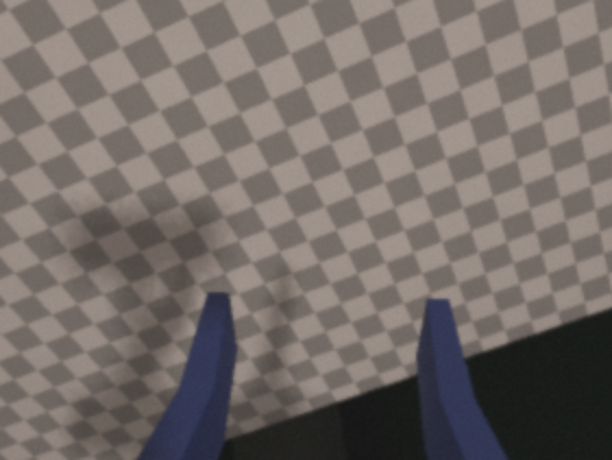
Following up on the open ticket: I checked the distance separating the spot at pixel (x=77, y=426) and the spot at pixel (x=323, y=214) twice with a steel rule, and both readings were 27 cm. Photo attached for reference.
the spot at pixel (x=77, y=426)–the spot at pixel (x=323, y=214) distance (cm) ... 27
